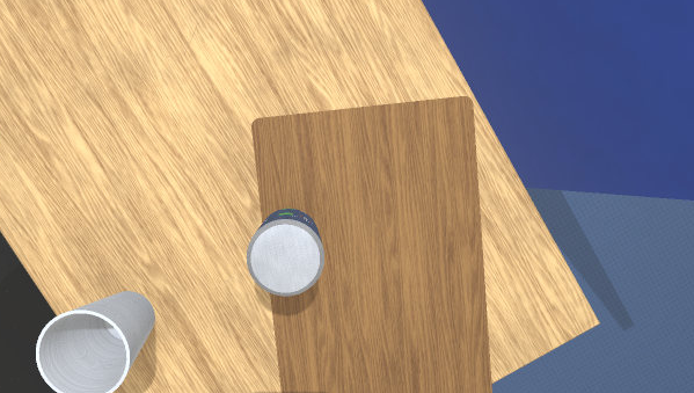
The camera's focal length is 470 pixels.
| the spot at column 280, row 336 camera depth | 20.3 inches |
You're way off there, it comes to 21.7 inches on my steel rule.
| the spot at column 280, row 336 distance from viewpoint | 21.7 inches |
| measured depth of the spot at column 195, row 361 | 21.4 inches |
